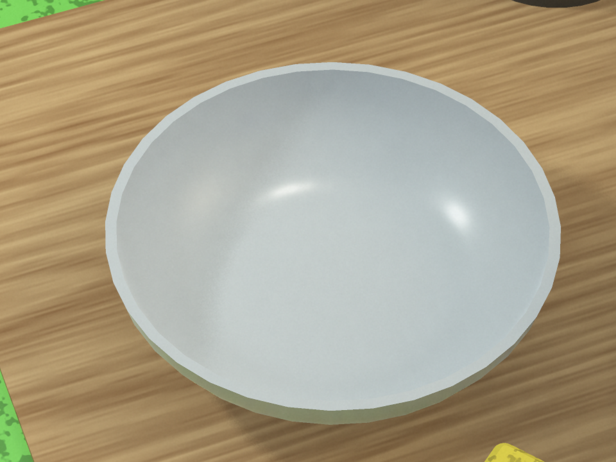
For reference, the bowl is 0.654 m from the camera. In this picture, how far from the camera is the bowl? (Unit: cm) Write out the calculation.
Distance from the camera = 65.4 cm (your figure)
So the depth is 65.4 cm.
